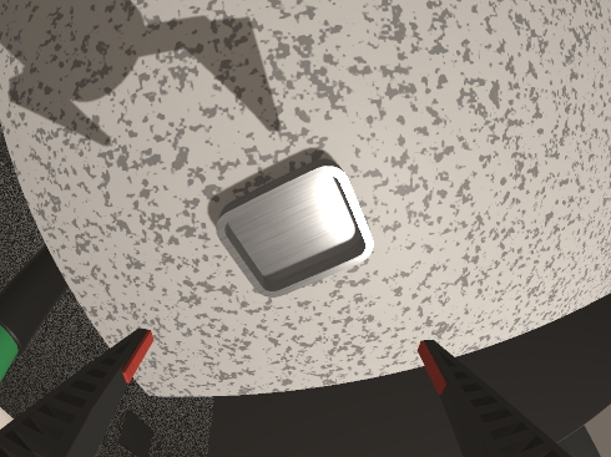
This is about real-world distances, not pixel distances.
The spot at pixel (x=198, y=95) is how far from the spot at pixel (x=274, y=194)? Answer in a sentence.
That's roughly 0.087 m.
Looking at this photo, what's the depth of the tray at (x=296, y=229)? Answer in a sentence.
I'd estimate 0.229 m.
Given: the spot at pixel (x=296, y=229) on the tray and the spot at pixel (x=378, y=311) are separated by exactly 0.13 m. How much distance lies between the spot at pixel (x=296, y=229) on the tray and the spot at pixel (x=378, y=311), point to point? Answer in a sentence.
That's given as 0.13 m.
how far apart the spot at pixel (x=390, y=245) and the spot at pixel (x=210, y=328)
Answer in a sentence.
It comes to 0.194 m.
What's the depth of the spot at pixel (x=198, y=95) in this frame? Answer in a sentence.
The camera is 0.18 m from the spot at pixel (x=198, y=95).
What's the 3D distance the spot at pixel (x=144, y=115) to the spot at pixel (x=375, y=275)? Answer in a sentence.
I get 0.235 m.
